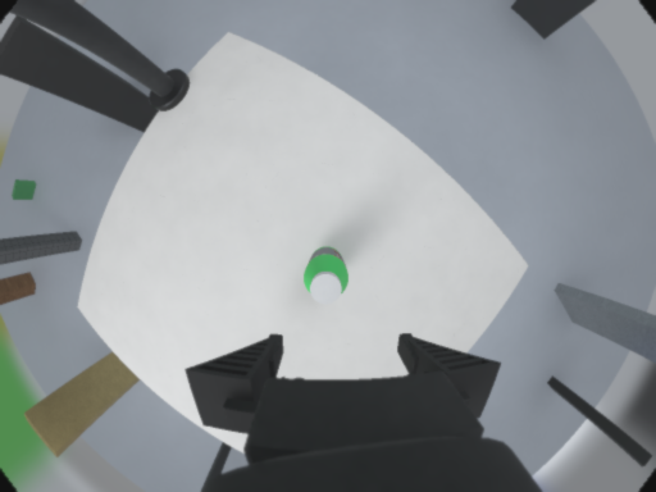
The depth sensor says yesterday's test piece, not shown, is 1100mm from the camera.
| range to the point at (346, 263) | 381mm. |
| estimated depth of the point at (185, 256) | 380mm. |
